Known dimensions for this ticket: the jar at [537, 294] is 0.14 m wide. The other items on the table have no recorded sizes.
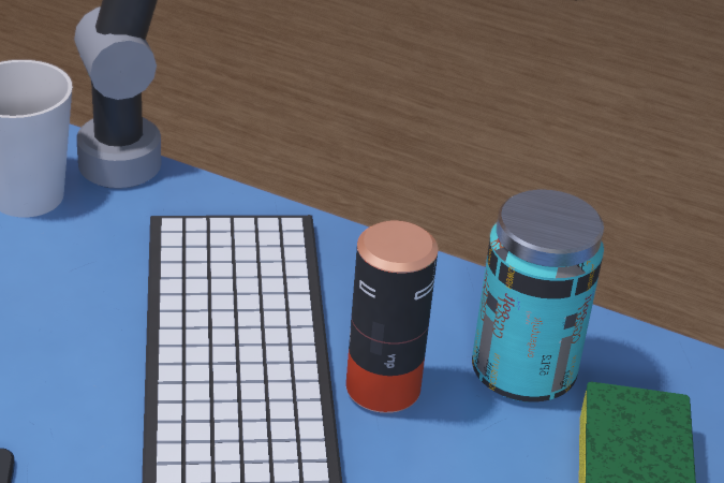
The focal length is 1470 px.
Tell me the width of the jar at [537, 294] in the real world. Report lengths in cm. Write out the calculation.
Physical size ~ 14.0 cm, as given
Answer: 14.0 cm
